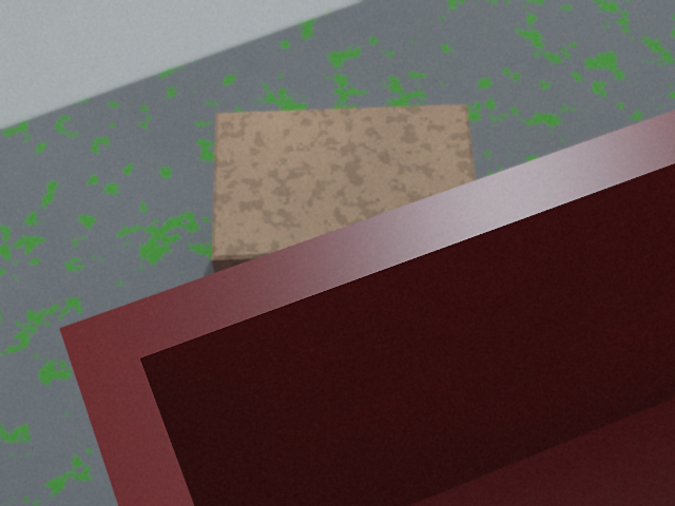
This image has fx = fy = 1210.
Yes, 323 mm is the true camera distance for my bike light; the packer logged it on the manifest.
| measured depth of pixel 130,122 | 371 mm |
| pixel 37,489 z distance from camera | 307 mm |
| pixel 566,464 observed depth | 306 mm |
